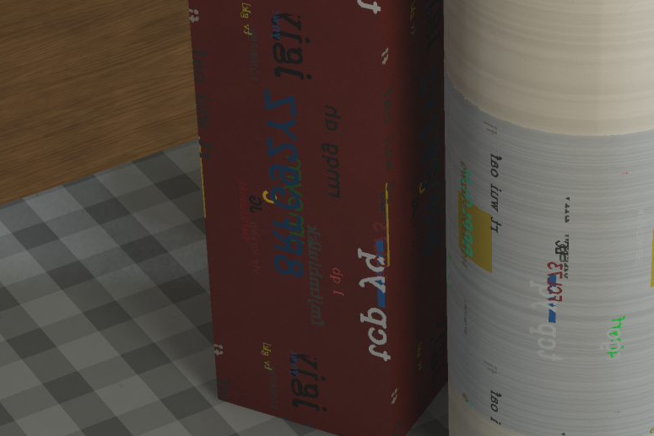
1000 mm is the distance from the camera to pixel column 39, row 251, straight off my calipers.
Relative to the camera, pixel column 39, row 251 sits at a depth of 1000 mm.
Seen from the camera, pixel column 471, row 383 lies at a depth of 844 mm.
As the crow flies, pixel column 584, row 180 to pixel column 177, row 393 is 208 mm.
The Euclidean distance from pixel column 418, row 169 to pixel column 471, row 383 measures 71 mm.
